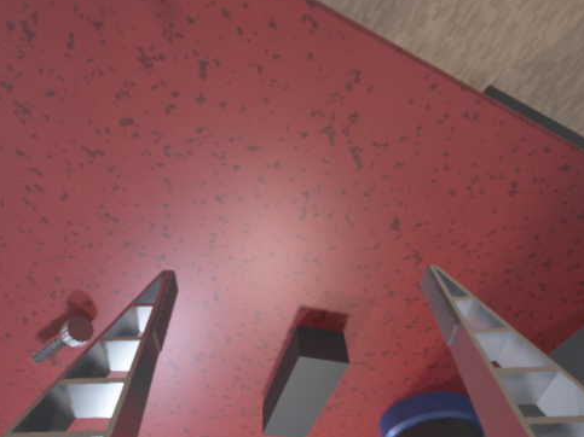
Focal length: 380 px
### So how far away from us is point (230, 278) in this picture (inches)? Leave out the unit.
9.6

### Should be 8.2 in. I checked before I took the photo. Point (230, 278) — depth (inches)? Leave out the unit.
8.2

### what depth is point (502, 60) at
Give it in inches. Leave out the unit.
33.2

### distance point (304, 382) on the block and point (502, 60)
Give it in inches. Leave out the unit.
34.9

